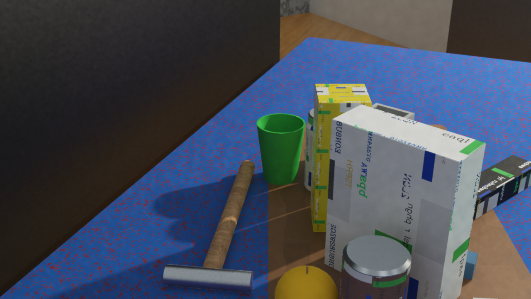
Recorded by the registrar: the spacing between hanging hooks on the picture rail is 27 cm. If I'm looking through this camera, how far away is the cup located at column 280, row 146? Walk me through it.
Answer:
True span ≈ 11.7 cm
Endpoints: (279, 113), (289, 183)
Span in pixels = √((289 - 279)² + (183 - 113)²) = 71 px
Focal length ≈ 650 px
Depth = focal length × true span / span in pixels = 650 × 11.7 / 71 = 107.1 cm
